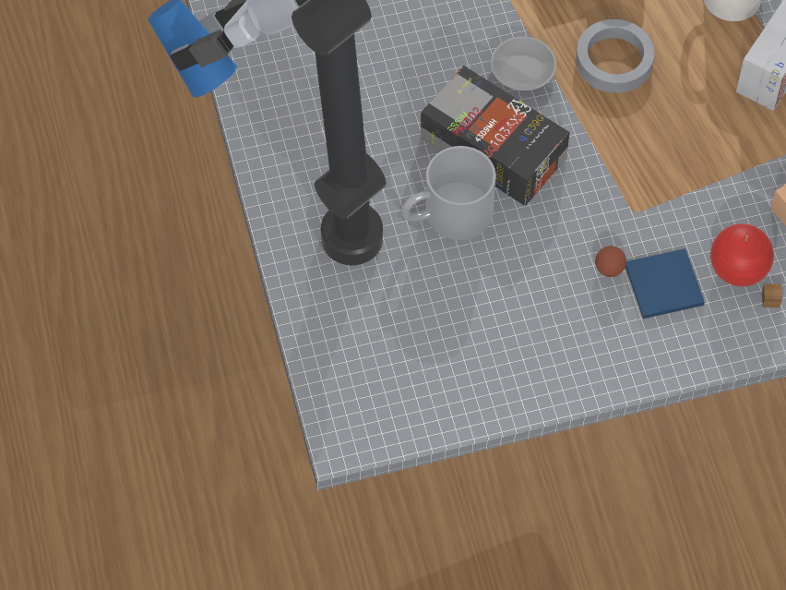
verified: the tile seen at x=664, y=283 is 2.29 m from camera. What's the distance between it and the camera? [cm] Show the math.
Distance from the camera = 229.0 cm (as stated)
So the depth is 229.0 cm.
